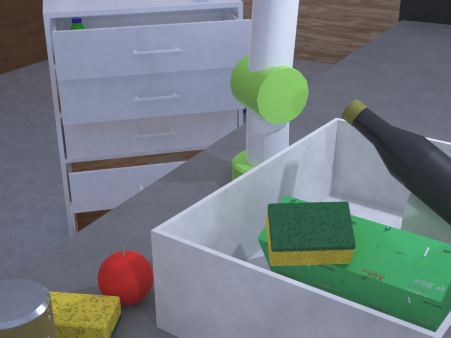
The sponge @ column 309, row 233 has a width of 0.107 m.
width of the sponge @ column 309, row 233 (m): 0.107
